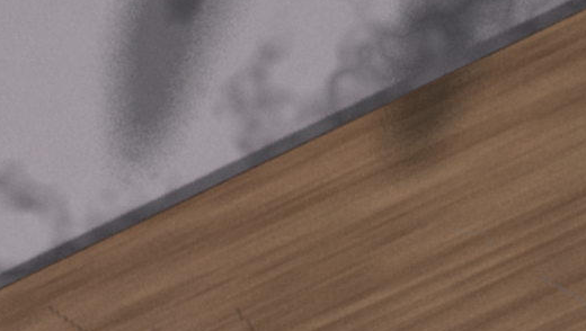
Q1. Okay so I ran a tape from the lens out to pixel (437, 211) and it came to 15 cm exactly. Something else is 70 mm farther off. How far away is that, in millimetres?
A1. It works out to 220 mm.

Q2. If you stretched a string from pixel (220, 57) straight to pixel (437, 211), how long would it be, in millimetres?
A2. The 3D distance between pixel (220, 57) and pixel (437, 211) comes to 46 mm.

